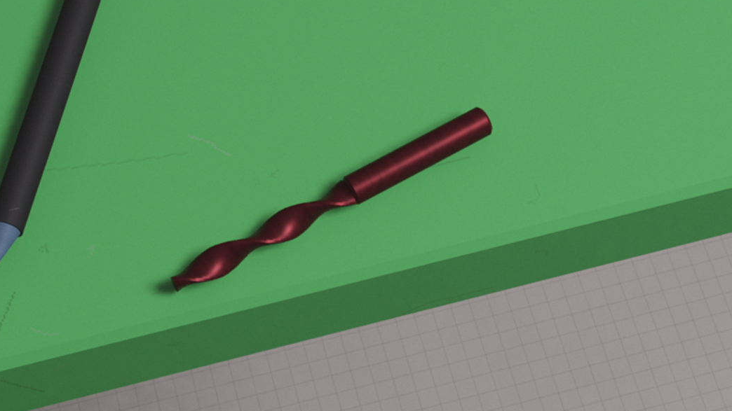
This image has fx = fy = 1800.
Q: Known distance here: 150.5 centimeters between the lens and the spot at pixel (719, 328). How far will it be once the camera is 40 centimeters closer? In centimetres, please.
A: 110.5 centimeters
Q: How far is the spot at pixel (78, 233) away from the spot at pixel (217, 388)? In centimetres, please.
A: 101.9 centimeters
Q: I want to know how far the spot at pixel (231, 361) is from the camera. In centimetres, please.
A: 150 centimeters
